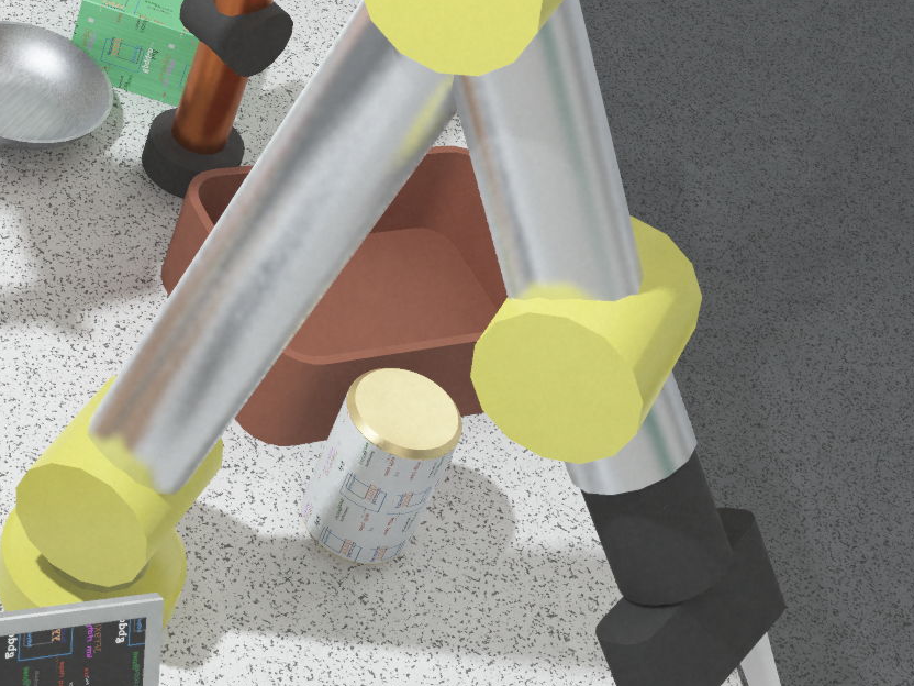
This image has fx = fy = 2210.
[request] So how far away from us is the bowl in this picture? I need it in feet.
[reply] 5.4ft
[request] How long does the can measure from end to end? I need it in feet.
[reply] 0.4ft
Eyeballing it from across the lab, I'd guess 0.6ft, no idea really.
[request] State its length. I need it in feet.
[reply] 0.4ft
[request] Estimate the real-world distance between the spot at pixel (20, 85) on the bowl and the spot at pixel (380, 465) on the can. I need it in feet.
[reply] 1.5ft
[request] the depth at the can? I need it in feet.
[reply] 4.4ft
